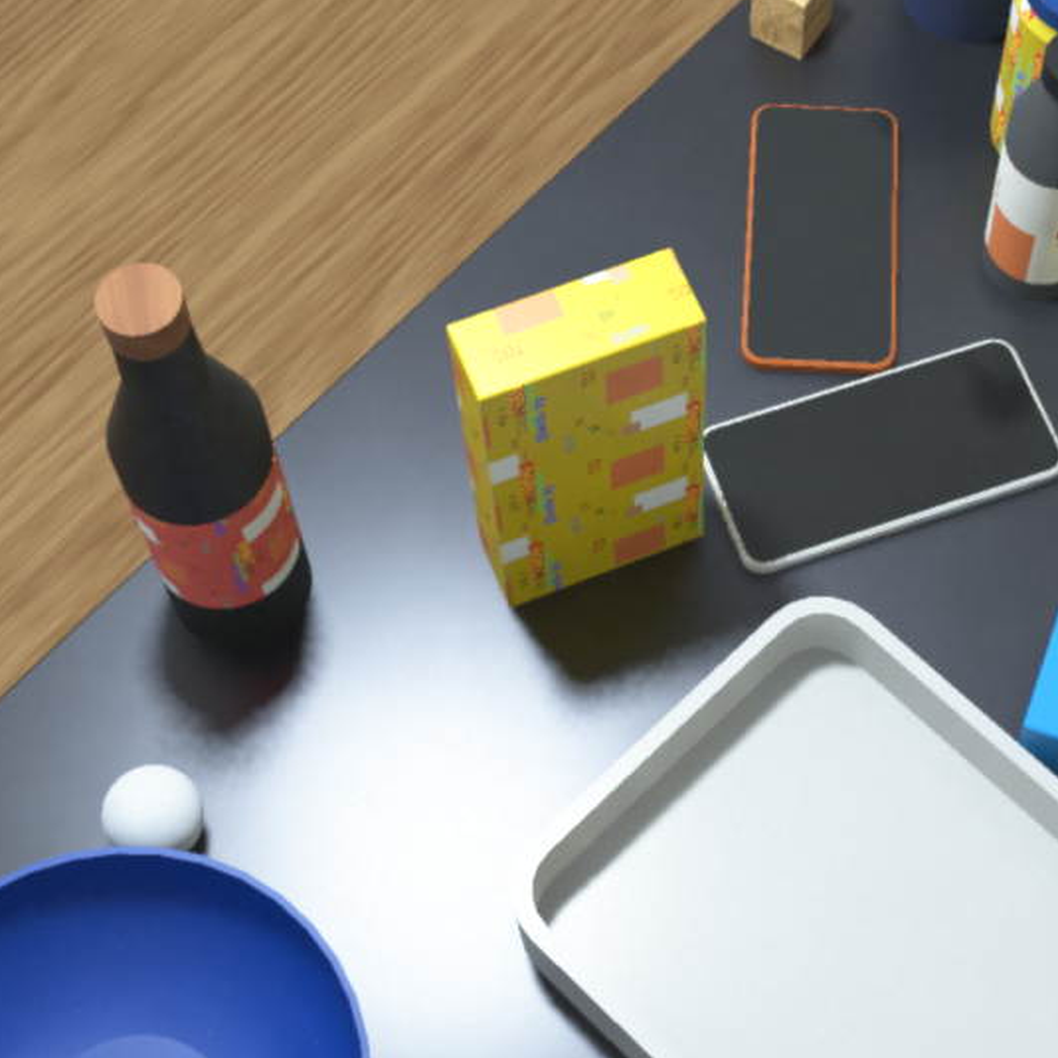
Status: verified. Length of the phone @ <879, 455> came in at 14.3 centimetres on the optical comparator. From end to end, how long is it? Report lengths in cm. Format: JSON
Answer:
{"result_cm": 14.3}
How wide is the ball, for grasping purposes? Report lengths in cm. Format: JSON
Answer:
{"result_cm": 3.6}
